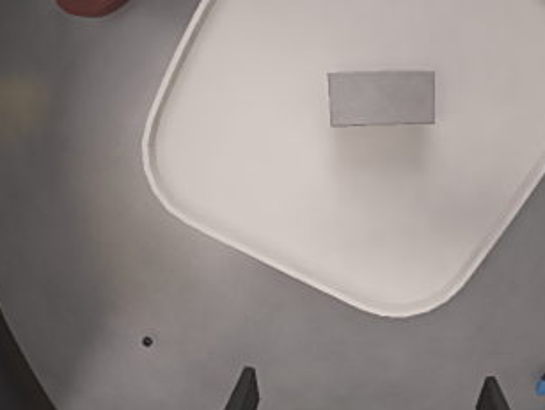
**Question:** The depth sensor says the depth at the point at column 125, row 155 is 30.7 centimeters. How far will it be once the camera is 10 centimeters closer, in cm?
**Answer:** 20.7 centimeters

